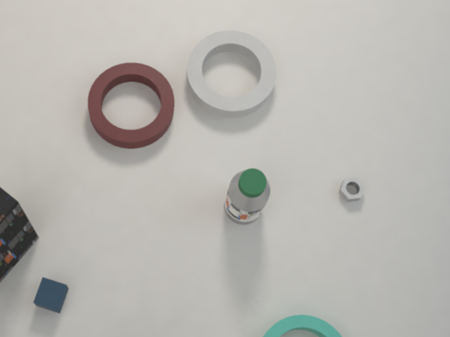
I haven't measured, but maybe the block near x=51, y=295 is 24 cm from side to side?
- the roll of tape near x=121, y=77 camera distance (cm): 97.8
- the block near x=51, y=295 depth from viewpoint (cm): 86.3
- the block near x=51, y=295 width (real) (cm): 3.2
